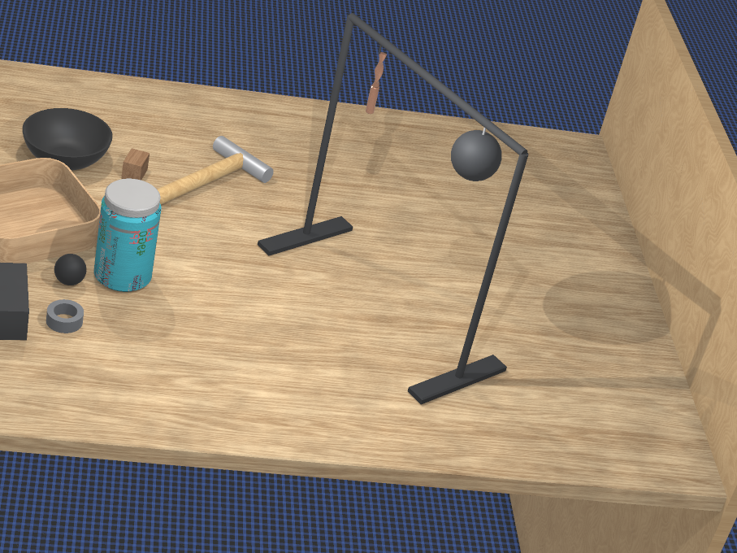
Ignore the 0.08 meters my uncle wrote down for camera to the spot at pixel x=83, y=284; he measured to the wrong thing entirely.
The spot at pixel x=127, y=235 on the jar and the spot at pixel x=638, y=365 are 0.77 meters apart.
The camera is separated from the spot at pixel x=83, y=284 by 2.29 meters.
